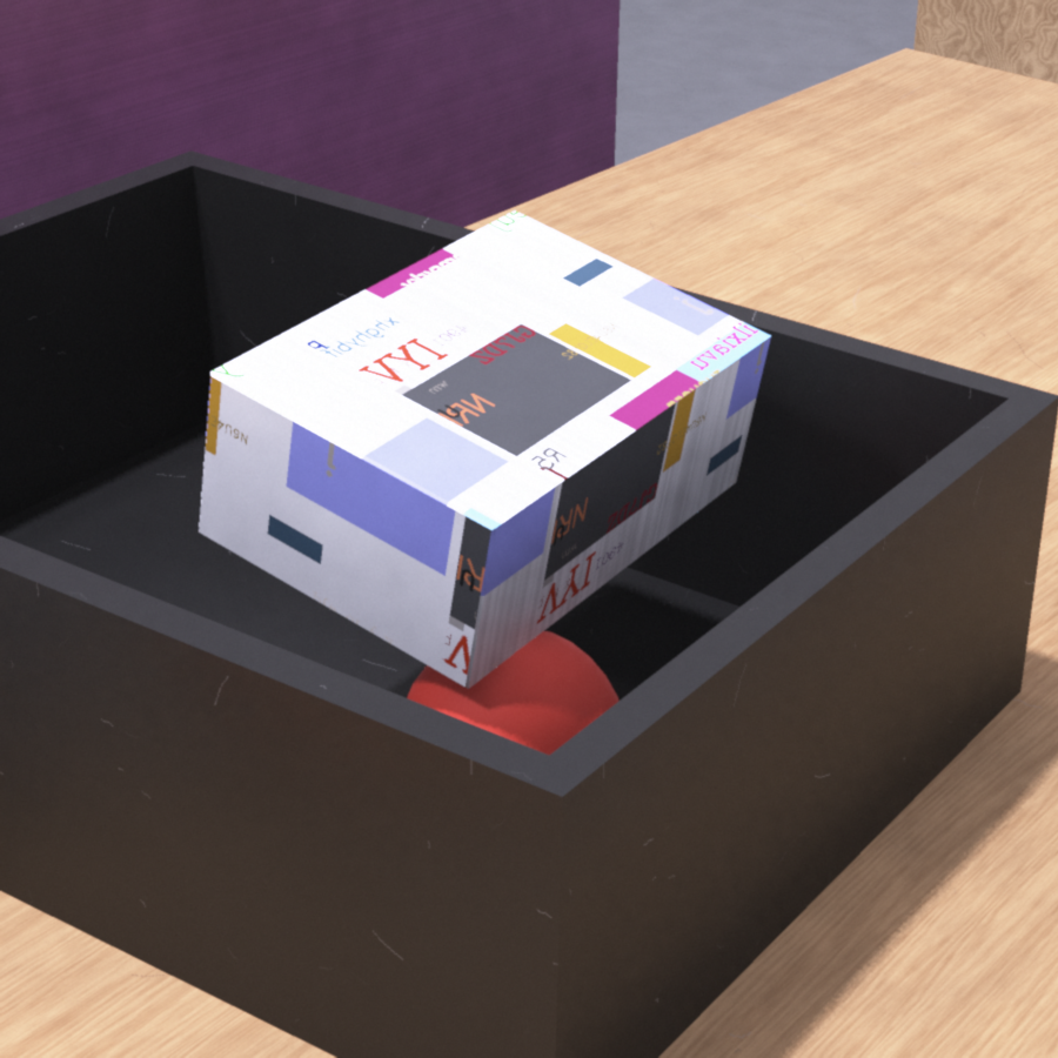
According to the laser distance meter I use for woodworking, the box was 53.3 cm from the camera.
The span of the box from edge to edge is 10.6 cm.
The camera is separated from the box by 53.3 cm.
